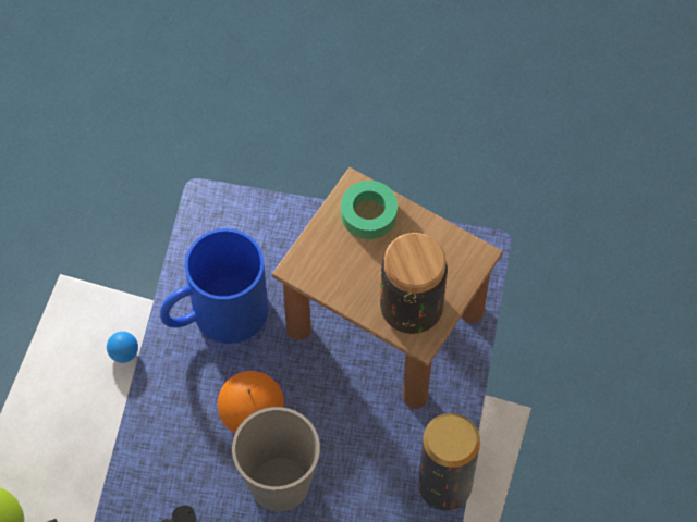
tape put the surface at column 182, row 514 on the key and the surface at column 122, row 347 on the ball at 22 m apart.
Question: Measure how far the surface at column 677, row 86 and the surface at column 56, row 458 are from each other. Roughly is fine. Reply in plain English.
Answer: Somewhere around 1.4 m.

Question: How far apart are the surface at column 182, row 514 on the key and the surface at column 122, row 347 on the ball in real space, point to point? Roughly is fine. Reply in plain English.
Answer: About 0.2 m, going by the photo. Is 22 m a typo?

